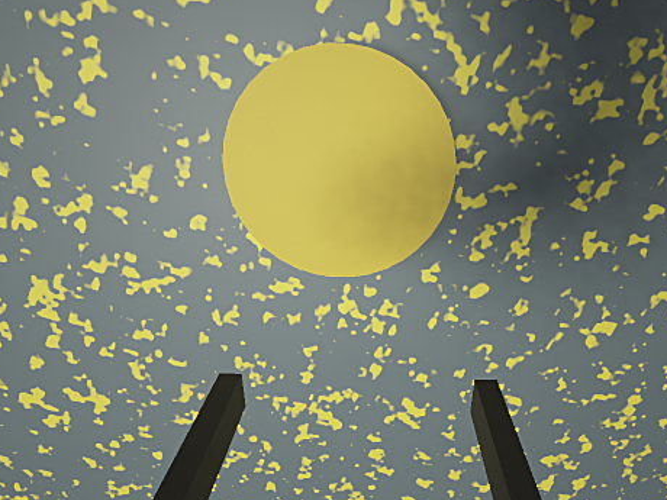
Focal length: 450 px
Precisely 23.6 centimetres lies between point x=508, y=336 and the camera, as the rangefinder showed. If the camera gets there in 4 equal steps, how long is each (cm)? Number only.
5.9
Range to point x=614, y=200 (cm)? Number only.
20.5
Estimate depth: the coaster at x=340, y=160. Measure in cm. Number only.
20.4
